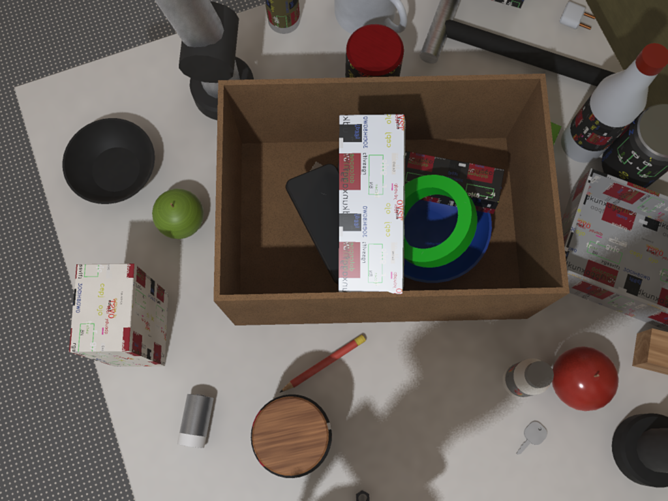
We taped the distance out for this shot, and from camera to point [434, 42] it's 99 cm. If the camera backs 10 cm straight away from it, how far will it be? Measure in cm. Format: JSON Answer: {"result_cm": 109}
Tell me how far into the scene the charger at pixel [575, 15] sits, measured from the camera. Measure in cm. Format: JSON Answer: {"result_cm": 101.4}
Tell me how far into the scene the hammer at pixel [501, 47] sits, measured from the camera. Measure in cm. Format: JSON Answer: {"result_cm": 99.3}
